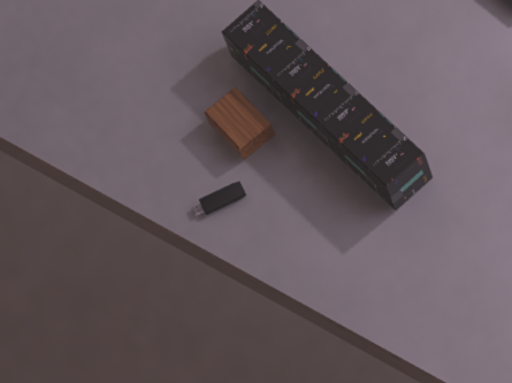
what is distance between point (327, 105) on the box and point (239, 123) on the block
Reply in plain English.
In the real scene, point (327, 105) on the box and point (239, 123) on the block are separated by 0.07 m, point to point.
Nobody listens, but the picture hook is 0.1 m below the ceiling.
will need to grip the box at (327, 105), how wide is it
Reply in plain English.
Width-wise, the box at (327, 105) comes in at 0.05 m.
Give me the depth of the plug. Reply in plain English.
Measured from the camera, the plug is 2.83 m away.
